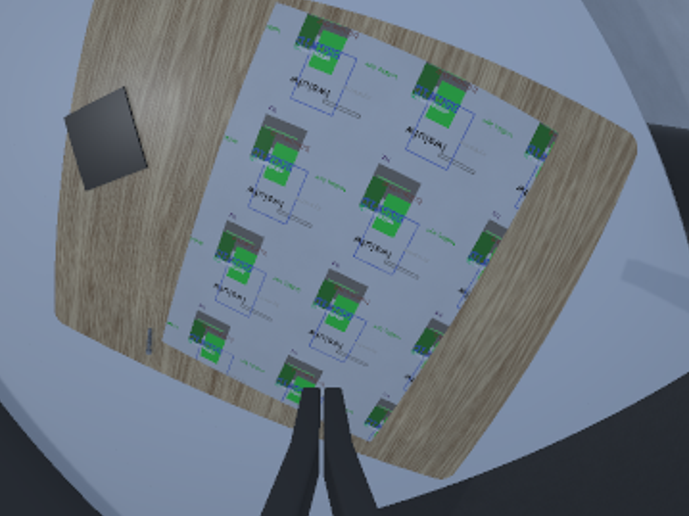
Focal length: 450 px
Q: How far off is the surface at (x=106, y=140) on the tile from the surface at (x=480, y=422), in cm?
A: about 39.1 cm
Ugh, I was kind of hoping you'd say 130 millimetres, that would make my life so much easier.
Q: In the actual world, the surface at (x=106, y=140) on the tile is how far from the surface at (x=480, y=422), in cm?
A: about 39.1 cm
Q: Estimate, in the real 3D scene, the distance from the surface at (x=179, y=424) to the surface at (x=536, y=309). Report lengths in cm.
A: about 35 cm
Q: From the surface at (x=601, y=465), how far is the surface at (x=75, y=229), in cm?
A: about 176.6 cm
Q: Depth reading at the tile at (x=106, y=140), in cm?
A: about 31.8 cm
